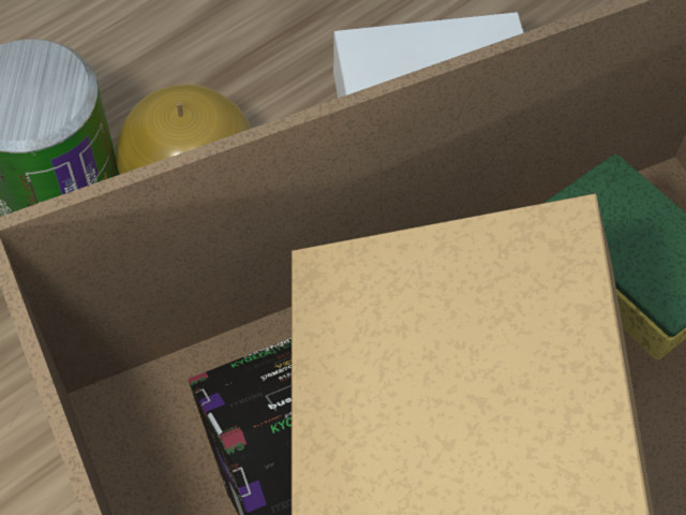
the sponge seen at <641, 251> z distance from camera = 62 centimeters
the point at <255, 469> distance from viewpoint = 55 centimeters
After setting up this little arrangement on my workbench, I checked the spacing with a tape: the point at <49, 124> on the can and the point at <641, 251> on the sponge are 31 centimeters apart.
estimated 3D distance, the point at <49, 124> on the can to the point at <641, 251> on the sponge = 31 centimeters
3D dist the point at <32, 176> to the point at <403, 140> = 20 centimeters
